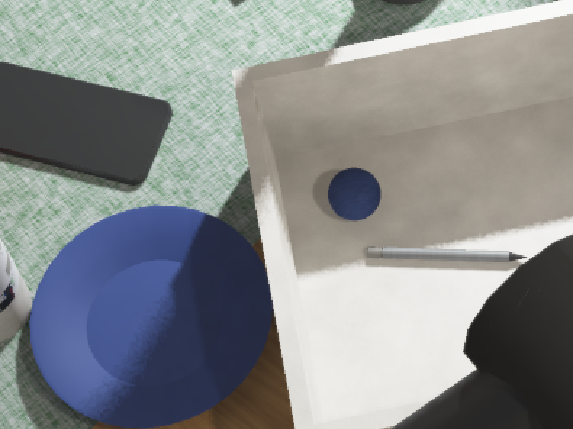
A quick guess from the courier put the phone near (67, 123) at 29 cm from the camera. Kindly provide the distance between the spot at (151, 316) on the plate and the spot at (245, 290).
roughly 7 cm

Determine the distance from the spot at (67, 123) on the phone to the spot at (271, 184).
roughly 23 cm

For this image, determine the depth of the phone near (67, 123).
roughly 183 cm

